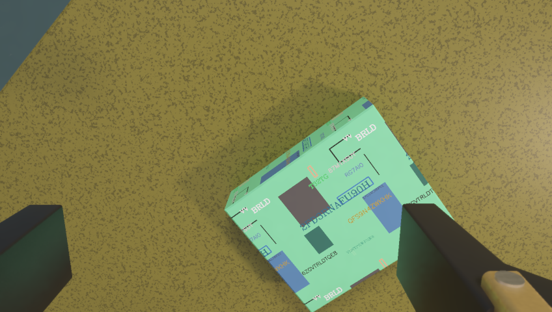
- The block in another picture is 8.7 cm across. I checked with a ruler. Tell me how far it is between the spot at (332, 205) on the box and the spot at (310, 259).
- Approximately 3.1 cm
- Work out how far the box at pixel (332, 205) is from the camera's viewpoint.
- Approximately 20.3 cm
